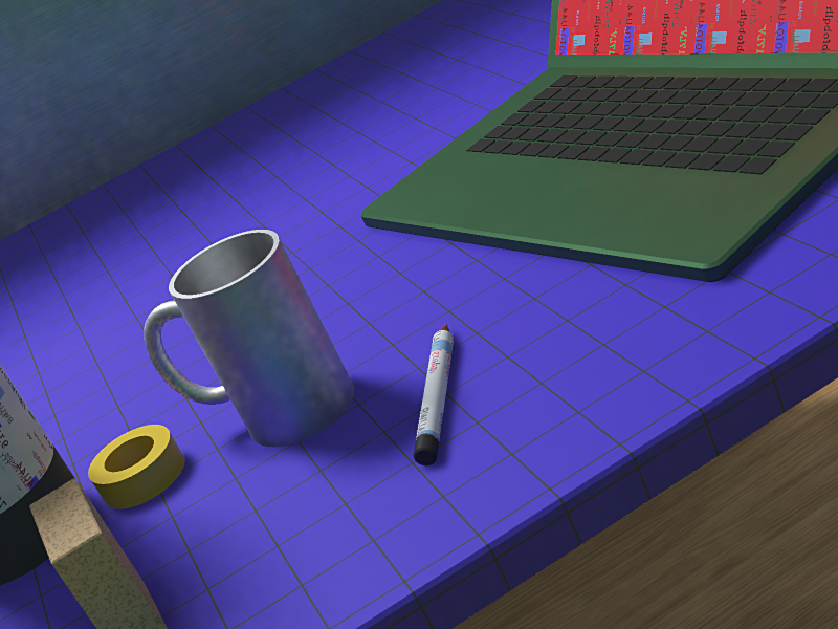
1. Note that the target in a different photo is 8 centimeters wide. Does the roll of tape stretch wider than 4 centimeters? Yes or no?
Yes
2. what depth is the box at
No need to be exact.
The distance between the lens and the box is 60 centimeters.
